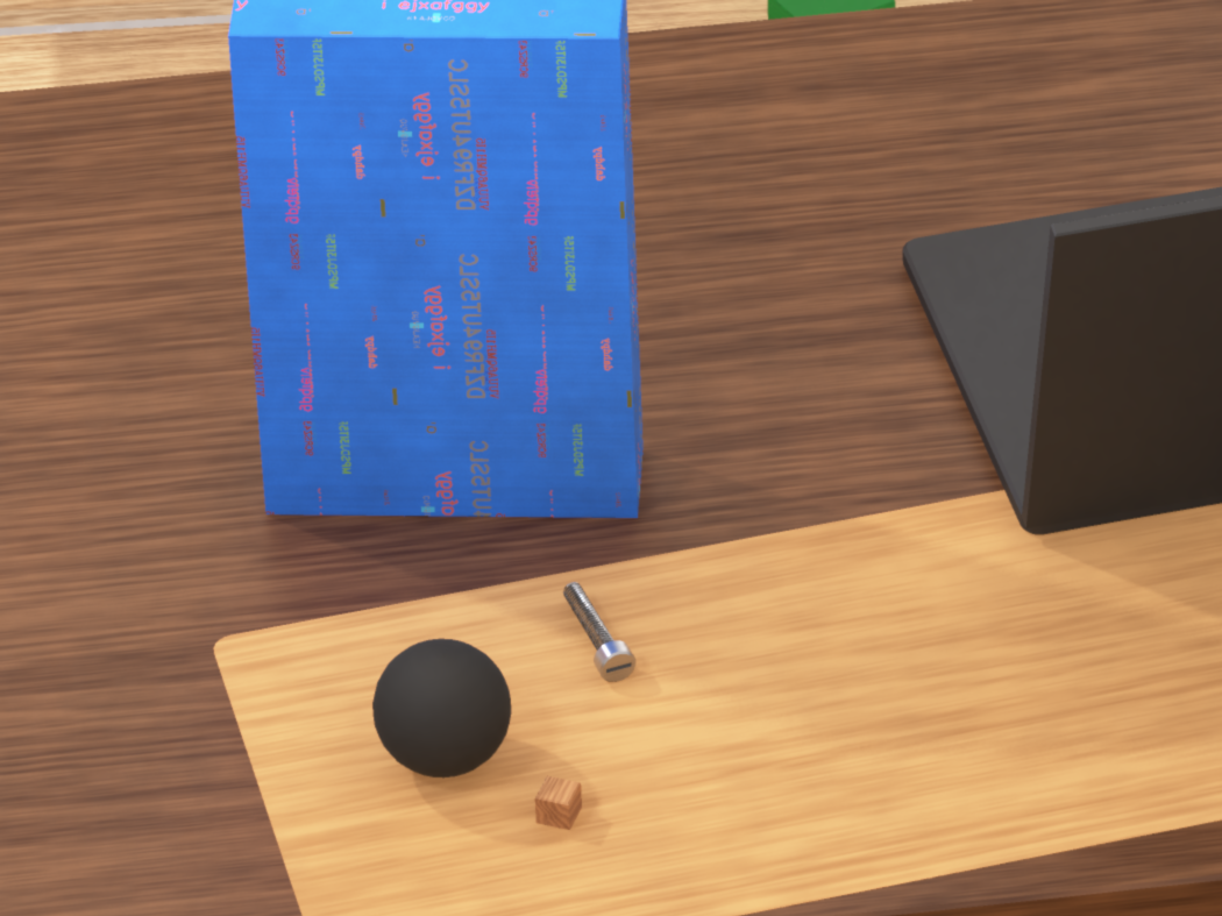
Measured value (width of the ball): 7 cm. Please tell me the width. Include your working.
Actual size = 7.0 cm, as given
No estimate is needed, so the answer is 7.0 cm.
